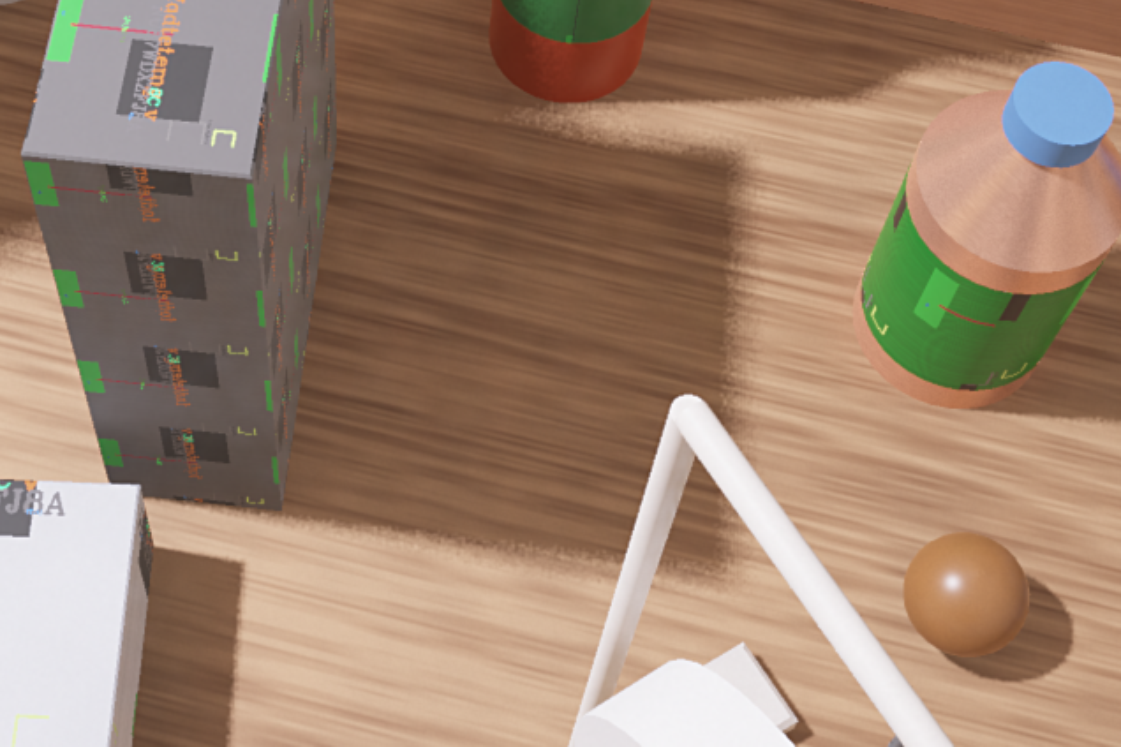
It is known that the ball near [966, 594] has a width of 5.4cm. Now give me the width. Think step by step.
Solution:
Actual size = 5.4 cm (from the question)
No estimate is needed, so the answer is 5.4 cm.
